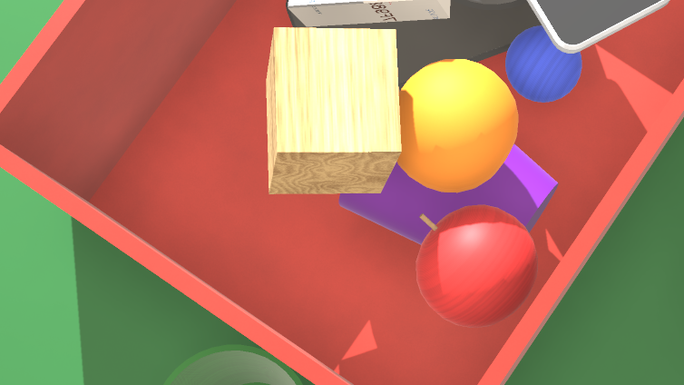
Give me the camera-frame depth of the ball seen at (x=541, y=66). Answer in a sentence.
I'd say 74.6 centimeters.
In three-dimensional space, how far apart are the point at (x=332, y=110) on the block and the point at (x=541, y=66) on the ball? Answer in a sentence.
It's about 17 centimeters.
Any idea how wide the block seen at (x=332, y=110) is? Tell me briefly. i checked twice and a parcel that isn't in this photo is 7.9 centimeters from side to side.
Roughly 6 centimeters.
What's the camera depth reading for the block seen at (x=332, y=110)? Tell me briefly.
Approximately 61.3 centimeters.
